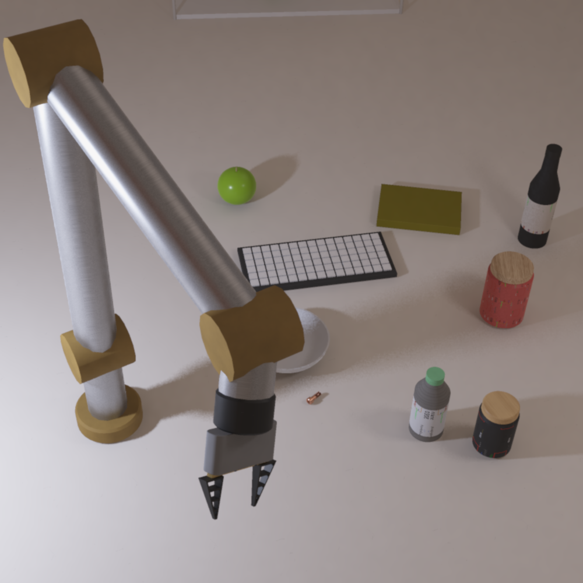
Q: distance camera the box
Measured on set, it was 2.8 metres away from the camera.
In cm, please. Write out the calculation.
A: Distance from the camera = 280.0 cm (as stated)
So the depth is 280.0 cm.
